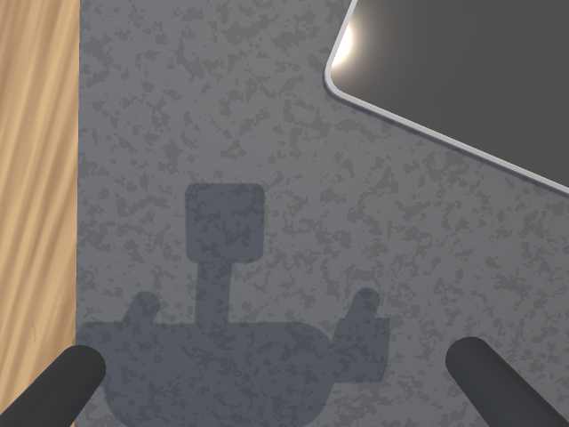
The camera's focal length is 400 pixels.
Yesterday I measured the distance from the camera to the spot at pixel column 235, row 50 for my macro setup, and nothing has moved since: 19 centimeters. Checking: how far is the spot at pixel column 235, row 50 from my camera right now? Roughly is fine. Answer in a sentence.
That's given as 19 centimeters.
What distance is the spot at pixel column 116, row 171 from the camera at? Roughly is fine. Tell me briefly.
20 centimeters from the camera.
